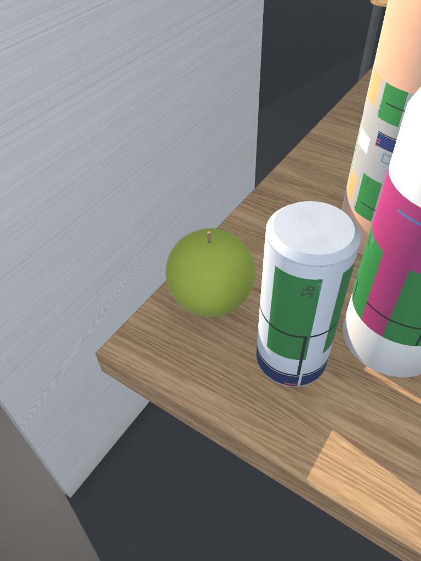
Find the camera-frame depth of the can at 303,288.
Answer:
approximately 0.271m
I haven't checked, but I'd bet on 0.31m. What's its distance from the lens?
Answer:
approximately 0.271m
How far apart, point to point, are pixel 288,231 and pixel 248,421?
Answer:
approximately 0.143m
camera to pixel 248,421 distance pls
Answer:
approximately 0.337m
